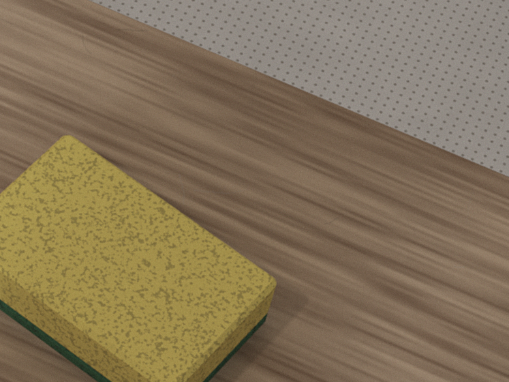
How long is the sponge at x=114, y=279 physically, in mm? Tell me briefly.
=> Maybe 111 millimeters.
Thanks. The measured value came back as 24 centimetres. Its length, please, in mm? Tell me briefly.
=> It's 240 millimeters long.
